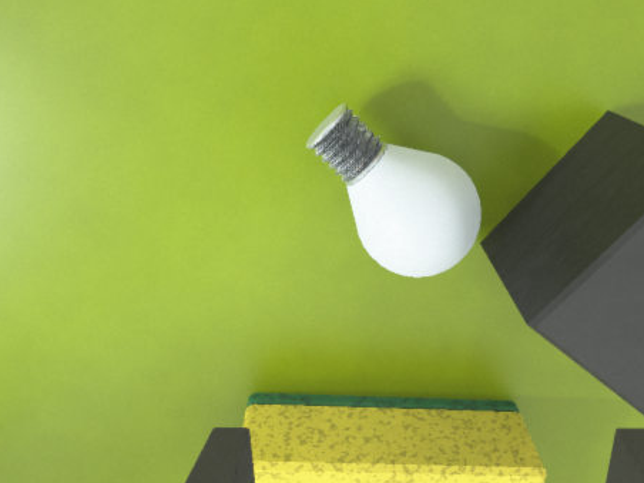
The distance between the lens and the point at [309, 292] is 0.211 m.
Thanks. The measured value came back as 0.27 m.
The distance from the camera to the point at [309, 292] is 0.27 m.
